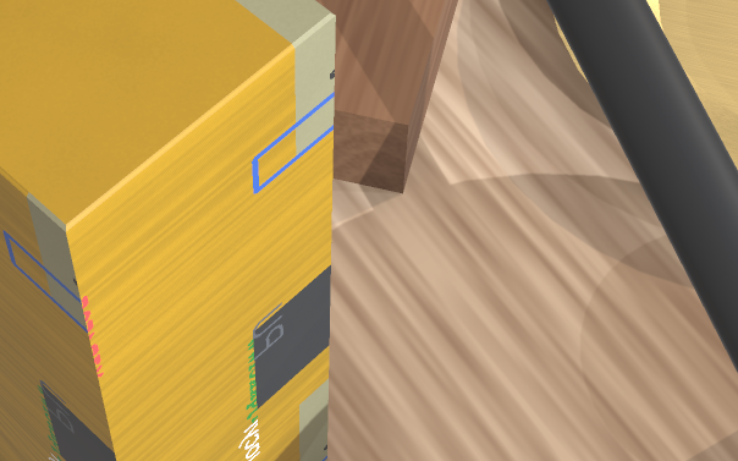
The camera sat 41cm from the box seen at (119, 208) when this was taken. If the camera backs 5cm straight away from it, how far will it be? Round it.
46cm
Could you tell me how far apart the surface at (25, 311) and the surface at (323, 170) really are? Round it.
9cm
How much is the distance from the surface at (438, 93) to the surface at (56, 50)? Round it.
34cm
